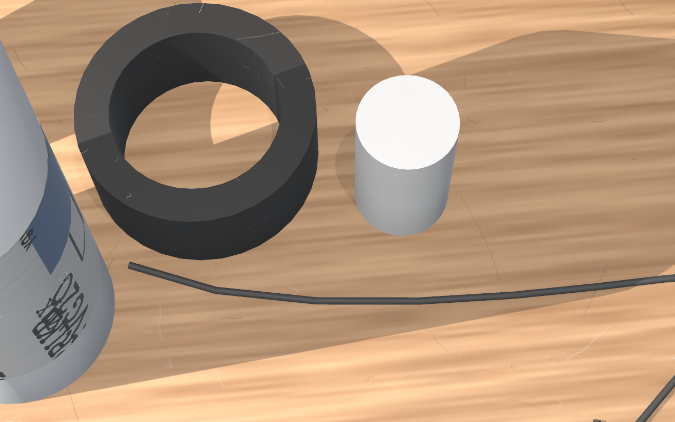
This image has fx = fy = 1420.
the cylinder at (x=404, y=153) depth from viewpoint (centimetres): 58.5
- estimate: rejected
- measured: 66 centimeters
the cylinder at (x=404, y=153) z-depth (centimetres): 66
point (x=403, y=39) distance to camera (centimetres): 78
